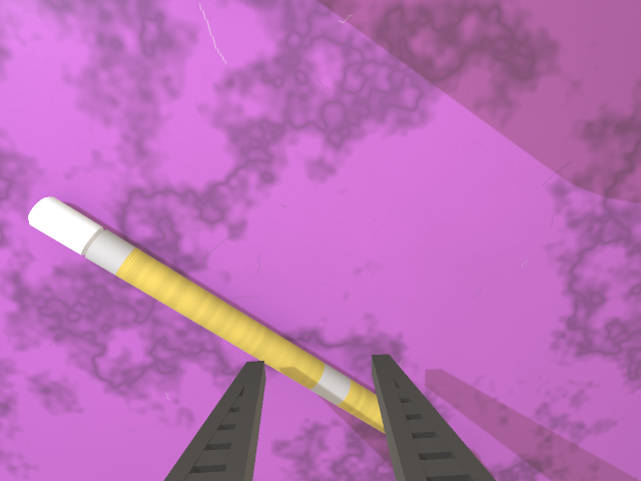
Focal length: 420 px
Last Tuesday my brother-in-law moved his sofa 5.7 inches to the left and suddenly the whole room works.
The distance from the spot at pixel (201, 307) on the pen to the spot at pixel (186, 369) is 1 inch.
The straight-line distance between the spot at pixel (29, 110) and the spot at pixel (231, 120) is 1.8 inches.
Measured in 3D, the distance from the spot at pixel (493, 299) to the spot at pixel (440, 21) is 2.9 inches.
